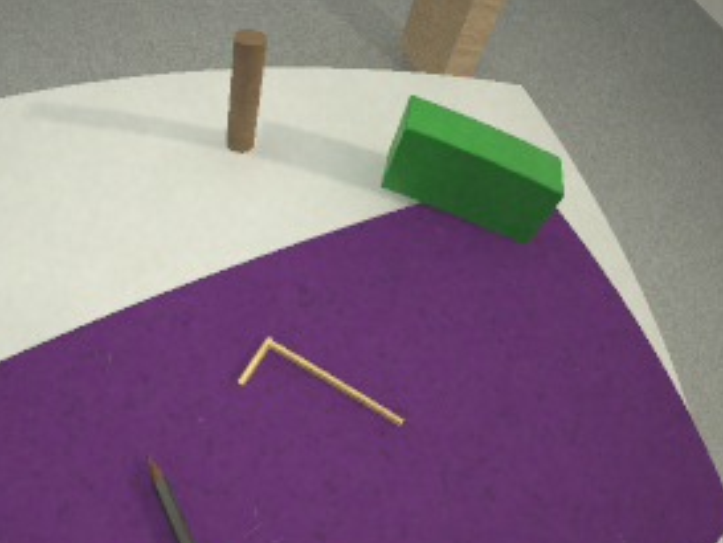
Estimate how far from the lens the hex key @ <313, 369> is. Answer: 29.1 cm
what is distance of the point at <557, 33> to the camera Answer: 230.8 cm
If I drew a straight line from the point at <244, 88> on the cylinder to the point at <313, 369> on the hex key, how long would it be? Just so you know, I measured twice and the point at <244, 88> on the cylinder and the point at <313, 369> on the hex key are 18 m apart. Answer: I think there's been a mix-up: it looks like 17.6 cm, not 18 m.
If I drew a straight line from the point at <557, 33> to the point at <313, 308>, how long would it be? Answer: 246.8 cm
